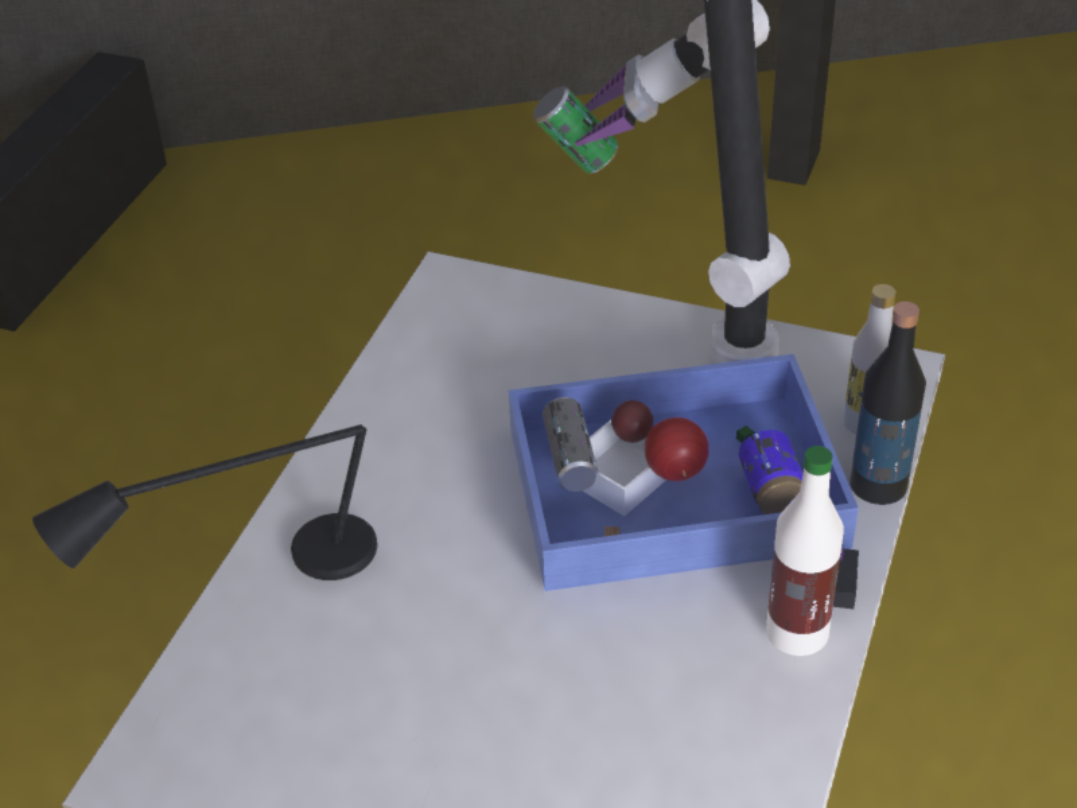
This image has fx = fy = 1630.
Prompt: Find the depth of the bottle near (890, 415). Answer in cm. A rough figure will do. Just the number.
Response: 203

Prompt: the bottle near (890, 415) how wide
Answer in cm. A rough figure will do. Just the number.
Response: 7

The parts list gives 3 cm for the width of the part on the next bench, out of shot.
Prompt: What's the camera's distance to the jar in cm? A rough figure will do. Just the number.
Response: 210

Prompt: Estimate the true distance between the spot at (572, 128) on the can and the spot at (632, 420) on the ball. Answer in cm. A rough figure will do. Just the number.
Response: 46

